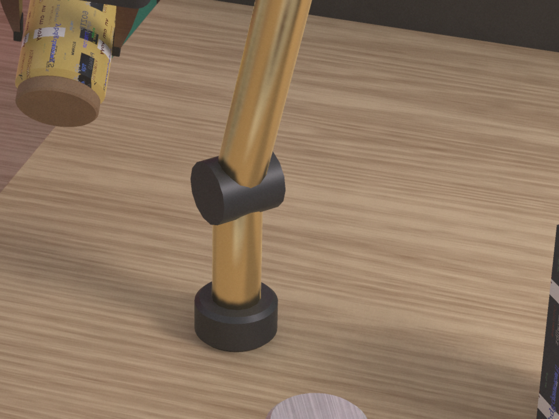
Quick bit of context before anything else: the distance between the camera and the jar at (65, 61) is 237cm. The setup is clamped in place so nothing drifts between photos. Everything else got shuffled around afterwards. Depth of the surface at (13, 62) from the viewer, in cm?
474cm
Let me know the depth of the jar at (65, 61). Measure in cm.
237cm
